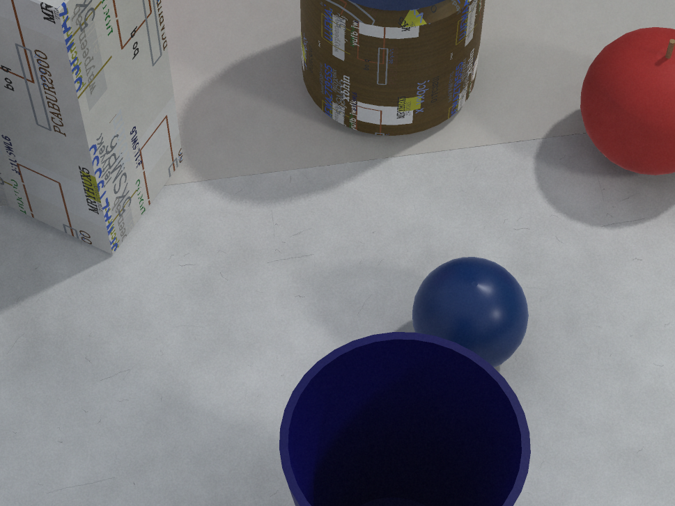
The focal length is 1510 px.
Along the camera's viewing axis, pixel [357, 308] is 668 mm out.
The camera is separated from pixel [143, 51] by 624 mm.
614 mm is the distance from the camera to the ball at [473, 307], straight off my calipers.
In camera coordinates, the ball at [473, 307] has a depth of 614 mm.
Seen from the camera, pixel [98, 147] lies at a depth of 623 mm.
